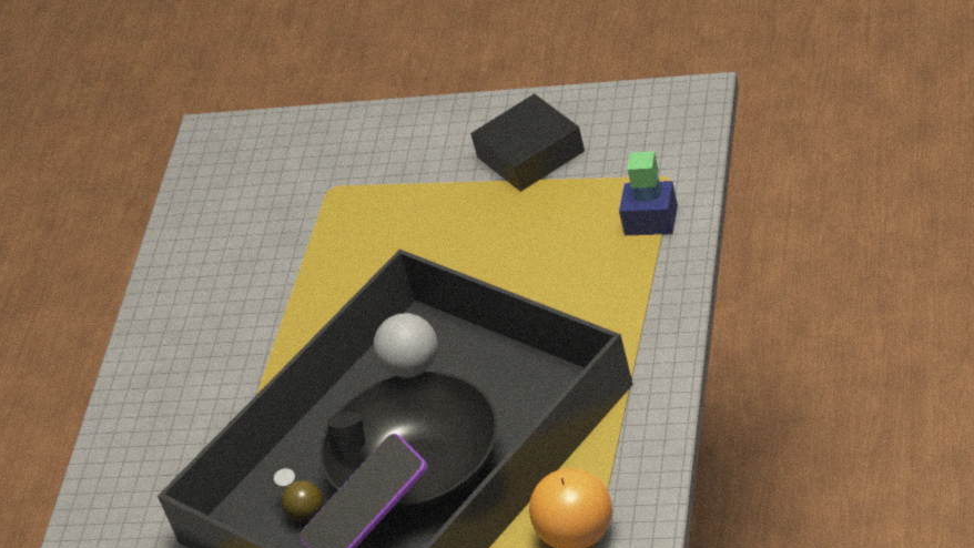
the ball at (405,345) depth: 2.59 m
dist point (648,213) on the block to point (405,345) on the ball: 0.35 m
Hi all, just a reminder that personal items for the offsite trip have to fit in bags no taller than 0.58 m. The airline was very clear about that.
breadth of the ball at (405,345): 0.07 m
